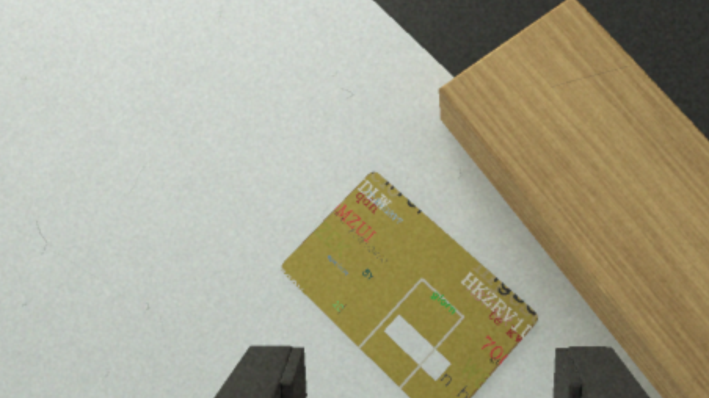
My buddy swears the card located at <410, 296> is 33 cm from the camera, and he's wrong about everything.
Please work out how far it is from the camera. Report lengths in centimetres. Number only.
25
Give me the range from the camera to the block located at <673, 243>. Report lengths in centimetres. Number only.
21
